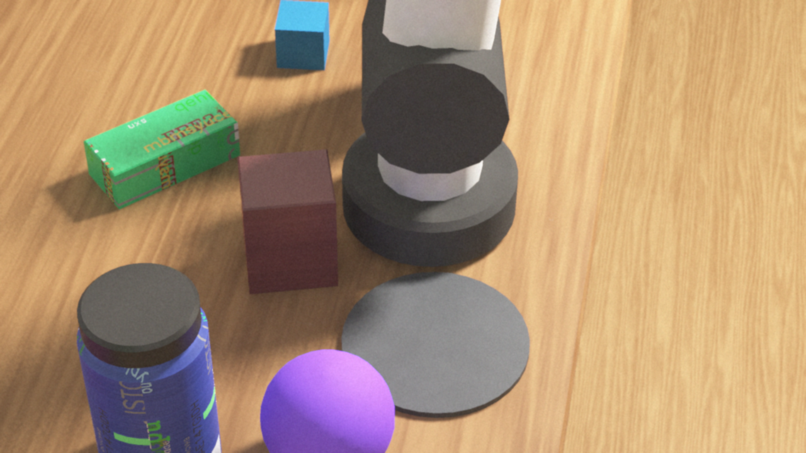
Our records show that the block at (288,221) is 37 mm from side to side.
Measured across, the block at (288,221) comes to 37 mm.
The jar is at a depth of 535 mm.
